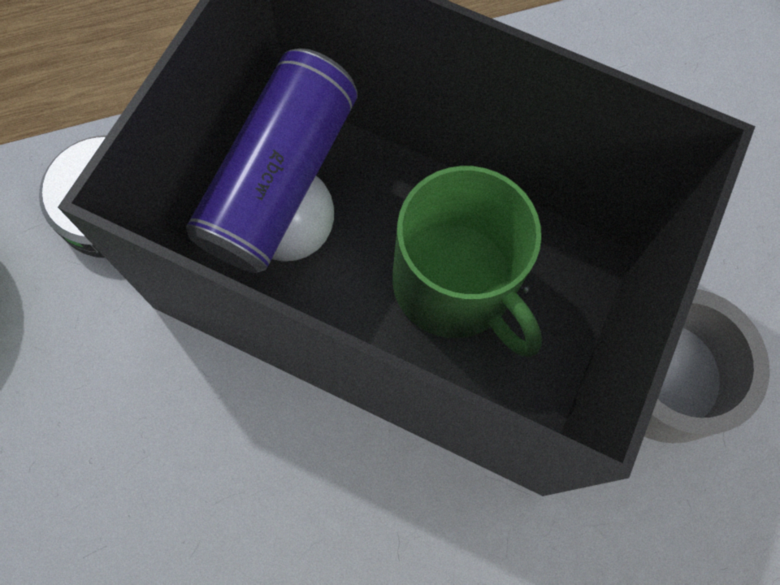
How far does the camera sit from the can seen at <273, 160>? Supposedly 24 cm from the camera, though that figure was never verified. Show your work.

True size ≈ 5.1 cm
Opposite edges: (236, 137), (313, 180)
Apparent size = √((313 − 236)² + (180 − 137)²) = 88 px
Focal length ≈ 730 px
Distance from the camera = focal length × true size / apparent size = 730 × 5.1 / 88 = 42.3 cm
